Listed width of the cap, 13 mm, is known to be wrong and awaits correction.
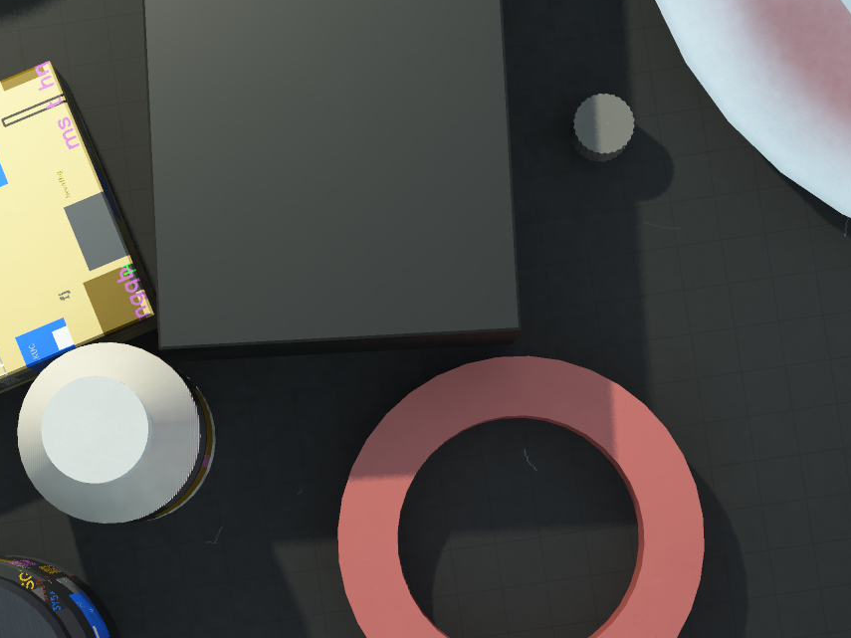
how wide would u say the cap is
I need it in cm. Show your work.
Distance ≈ 96.2 cm
Endpoints: (575, 114), (628, 141)
Size in the image = √((628 − 575)² + (141 − 114)²) = 59 px
Focal length ≈ 3090 px
Real size = distance × size in the image ÷ focal length = 96.2 × 59 ÷ 3090 = 1.8 cm
